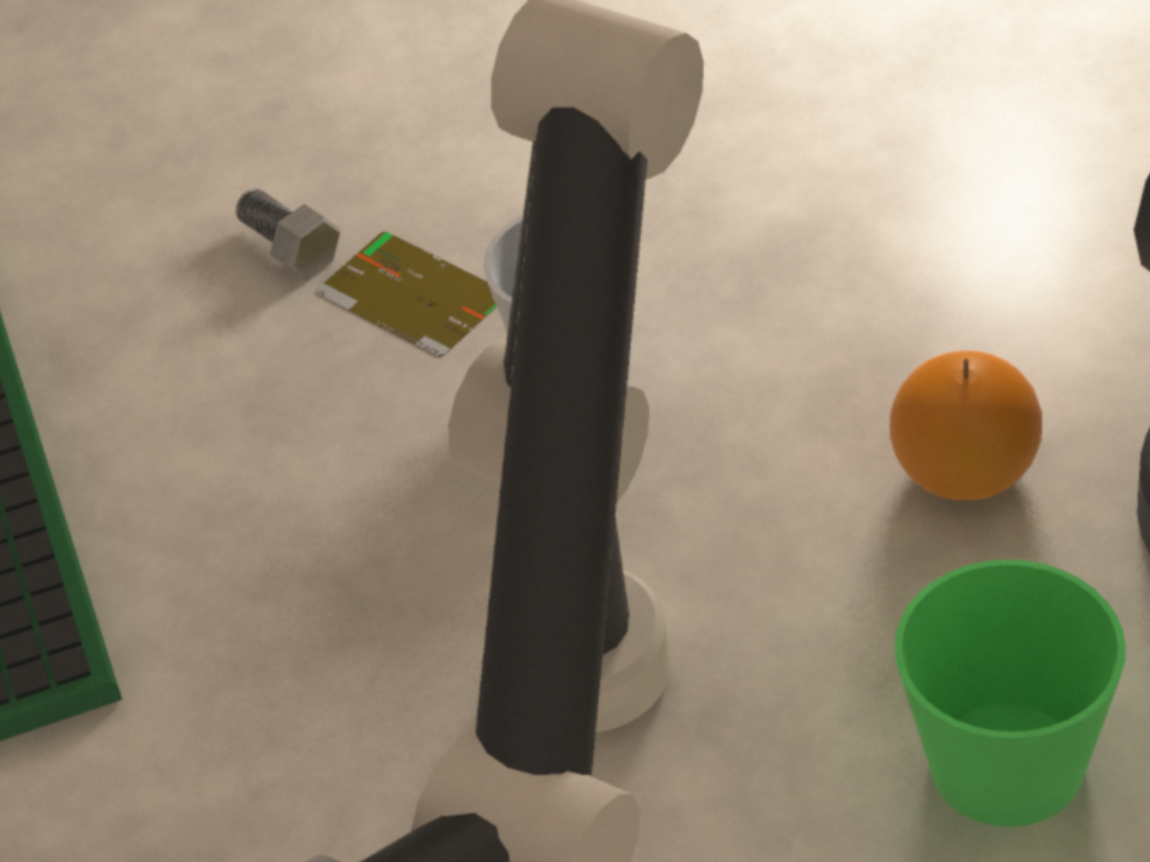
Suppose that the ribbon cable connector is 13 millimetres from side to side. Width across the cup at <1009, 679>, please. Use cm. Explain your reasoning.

Depth ≈ 112.3 cm
Endpoints: (895, 650), (1101, 725)
Apparent span = √((1101 − 895)² + (725 − 650)²) = 219 px
Focal length ≈ 2810 px
Real span = depth × apparent span ÷ focal length = 112.3 × 219 ÷ 2810 = 8.8 cm
